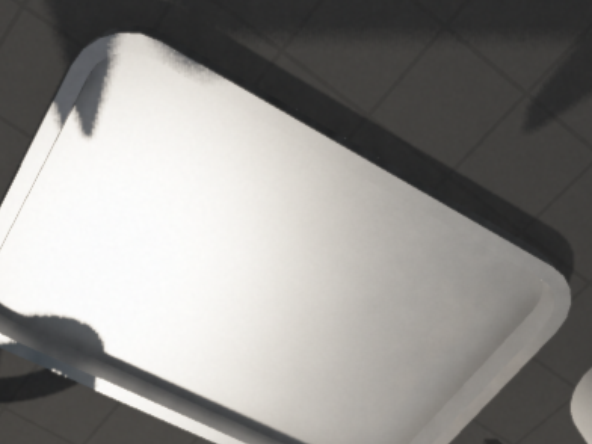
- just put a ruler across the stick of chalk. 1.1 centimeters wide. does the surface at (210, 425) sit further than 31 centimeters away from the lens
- no
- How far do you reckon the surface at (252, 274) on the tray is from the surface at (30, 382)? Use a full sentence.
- The straight-line distance between the surface at (252, 274) on the tray and the surface at (30, 382) is 8.8 centimeters.
